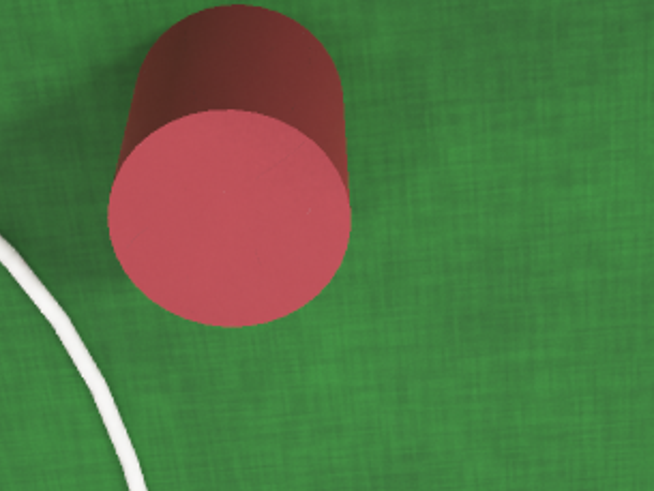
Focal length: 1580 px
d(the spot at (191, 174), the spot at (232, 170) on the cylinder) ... 0.3 in
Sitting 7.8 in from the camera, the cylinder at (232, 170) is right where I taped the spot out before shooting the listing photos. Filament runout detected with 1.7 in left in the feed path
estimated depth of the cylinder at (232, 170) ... 7.8 in
